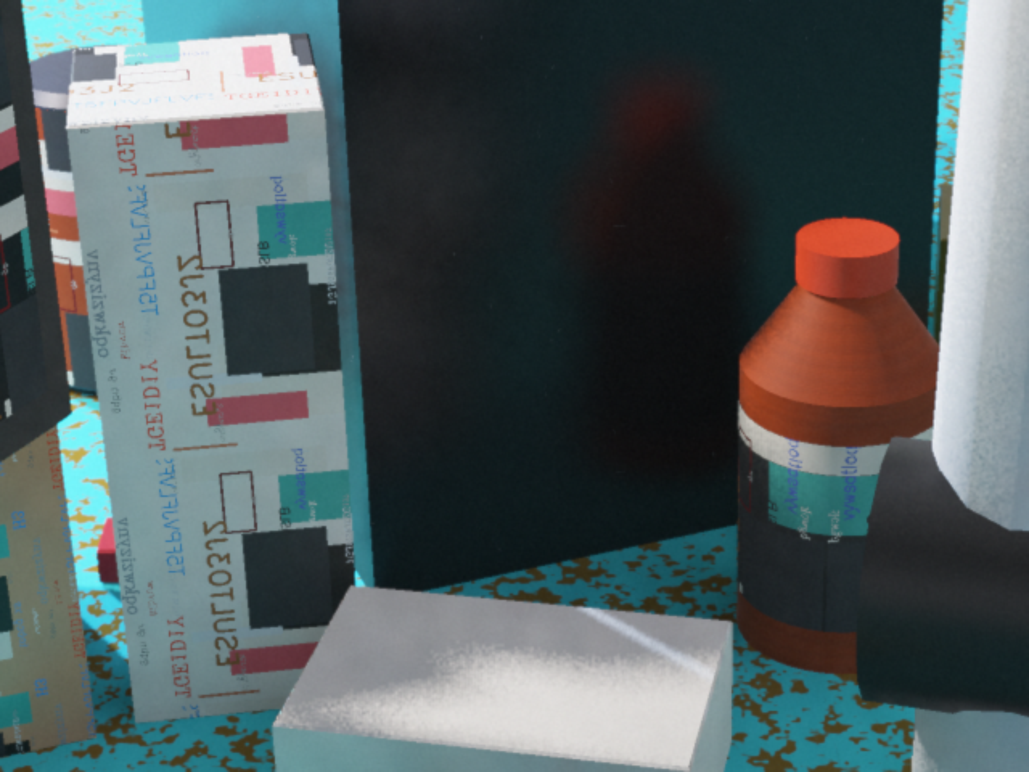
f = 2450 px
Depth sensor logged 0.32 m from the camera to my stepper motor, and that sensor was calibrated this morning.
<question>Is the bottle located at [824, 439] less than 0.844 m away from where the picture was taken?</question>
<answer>yes</answer>
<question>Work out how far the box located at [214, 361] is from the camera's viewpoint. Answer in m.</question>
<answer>0.689</answer>
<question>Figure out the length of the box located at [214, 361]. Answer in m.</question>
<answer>0.201</answer>
